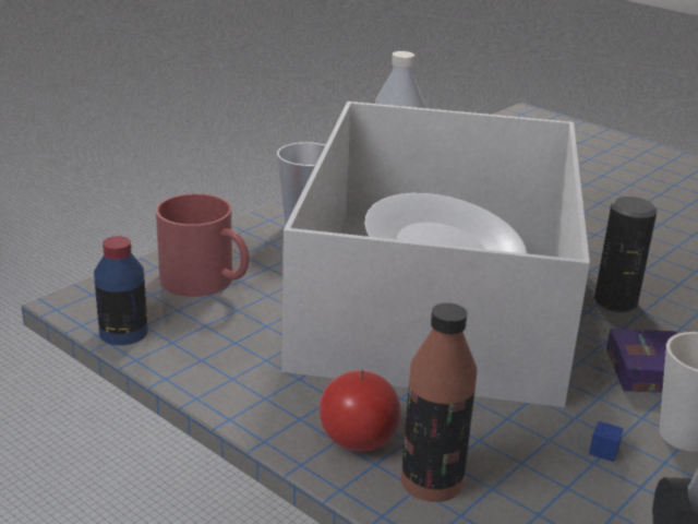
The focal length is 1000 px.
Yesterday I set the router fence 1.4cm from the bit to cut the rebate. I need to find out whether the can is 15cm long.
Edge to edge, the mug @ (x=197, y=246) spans 10.6cm.
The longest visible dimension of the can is 13.9cm.
